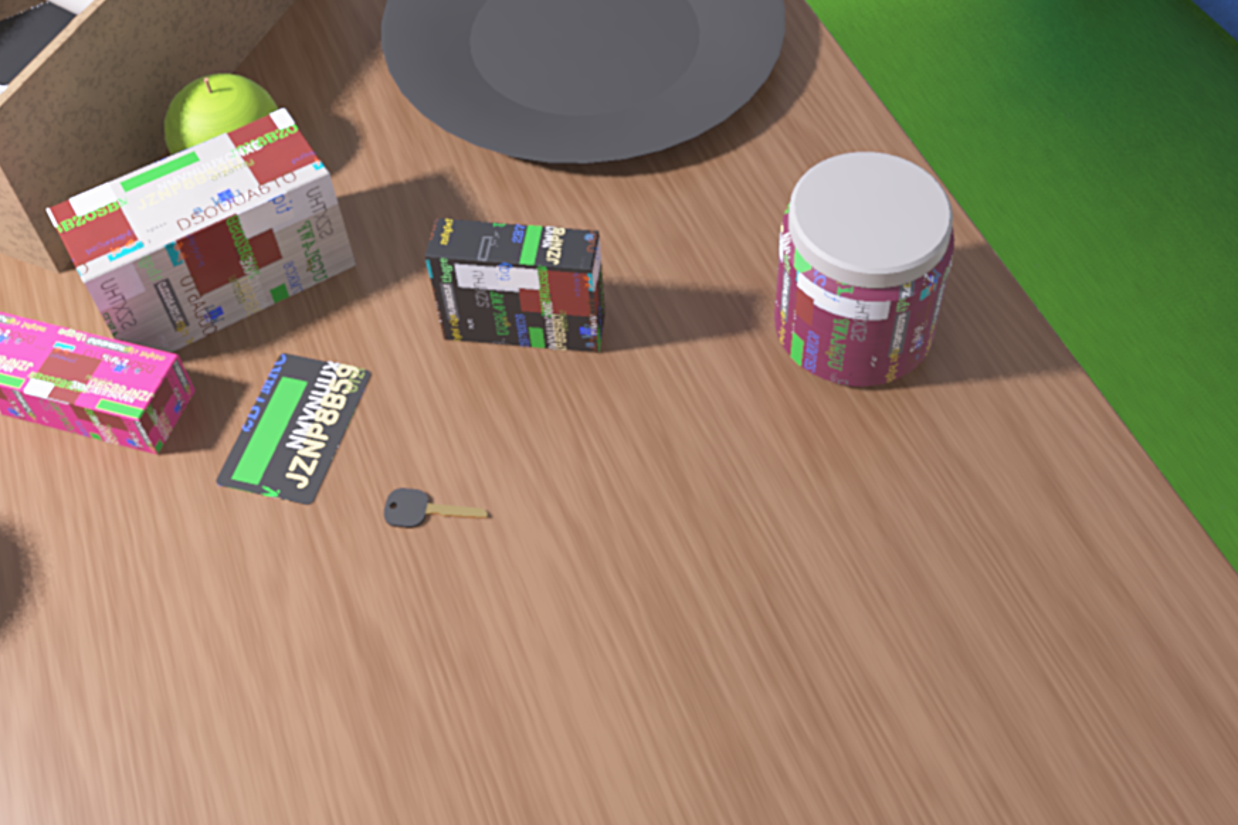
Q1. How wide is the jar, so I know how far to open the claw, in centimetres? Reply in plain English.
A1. Around 8.4 cm, I'd say.

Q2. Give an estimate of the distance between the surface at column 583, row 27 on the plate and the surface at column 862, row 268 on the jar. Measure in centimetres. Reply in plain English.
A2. Roughly 33.5 cm in a straight line.

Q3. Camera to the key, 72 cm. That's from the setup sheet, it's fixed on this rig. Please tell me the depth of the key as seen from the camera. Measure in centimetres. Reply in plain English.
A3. No need to estimate: it's 72 cm.

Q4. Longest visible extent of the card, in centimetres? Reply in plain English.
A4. It's 8.2 cm long.

